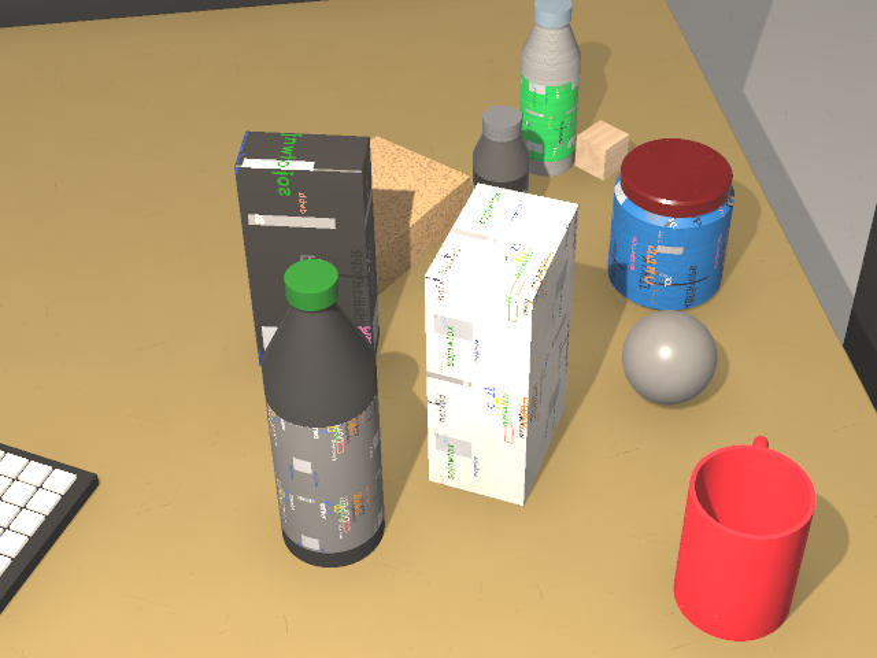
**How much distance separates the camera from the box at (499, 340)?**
89.7cm

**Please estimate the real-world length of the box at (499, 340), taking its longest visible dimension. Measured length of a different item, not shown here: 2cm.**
20.5cm

